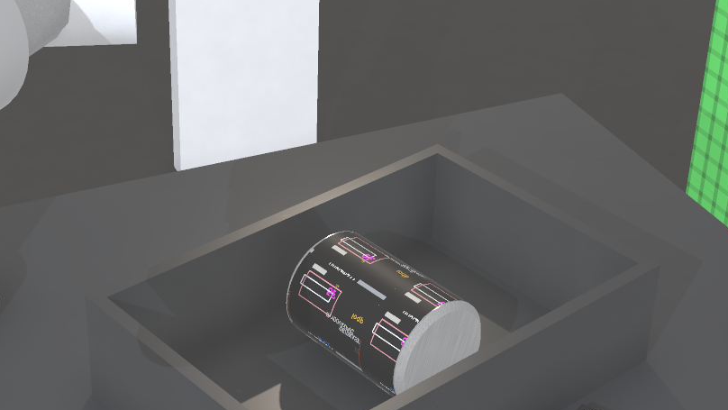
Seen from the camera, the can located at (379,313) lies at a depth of 0.96 m.
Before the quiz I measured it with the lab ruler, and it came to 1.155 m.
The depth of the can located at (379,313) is 1.155 m.
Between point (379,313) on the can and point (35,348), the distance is 0.286 m.
